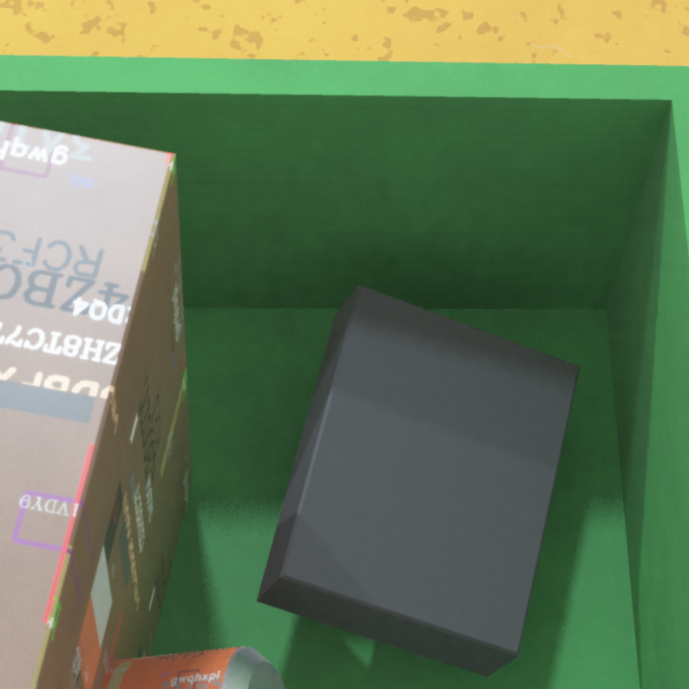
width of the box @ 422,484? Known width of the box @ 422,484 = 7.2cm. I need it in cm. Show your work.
Actual size ≈ 7.2 cm (from the question)
Answer: 7.2 cm
